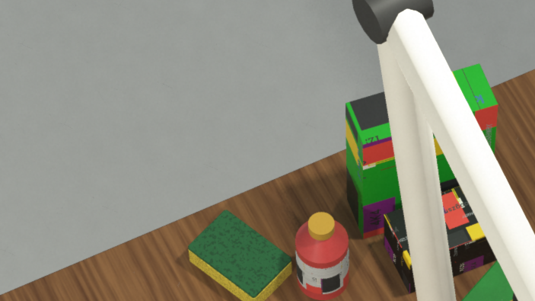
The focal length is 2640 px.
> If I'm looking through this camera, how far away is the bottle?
Roughly 3.02 m from the viewpoint.
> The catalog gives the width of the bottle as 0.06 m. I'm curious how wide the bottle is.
0.06 m, as you mentioned.
